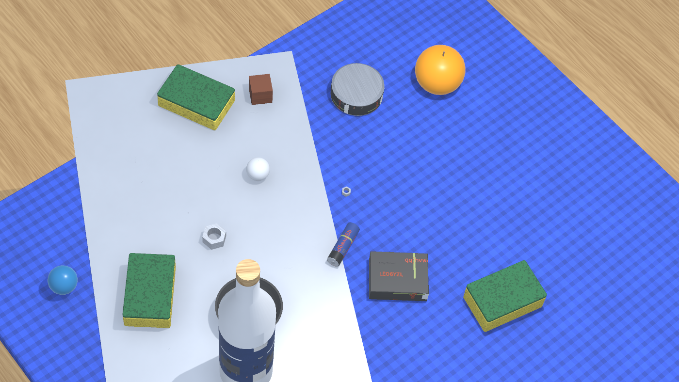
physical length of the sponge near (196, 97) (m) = 0.11
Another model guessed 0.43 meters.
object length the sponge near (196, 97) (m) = 0.11
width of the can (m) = 0.08
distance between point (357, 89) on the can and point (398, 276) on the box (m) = 0.34
